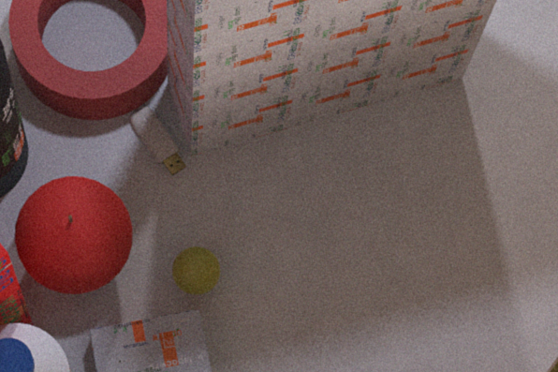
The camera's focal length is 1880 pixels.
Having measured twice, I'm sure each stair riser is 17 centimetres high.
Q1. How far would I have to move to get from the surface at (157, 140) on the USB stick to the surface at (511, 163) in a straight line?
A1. ~25 centimetres

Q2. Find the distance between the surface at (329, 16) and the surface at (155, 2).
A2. ~21 centimetres

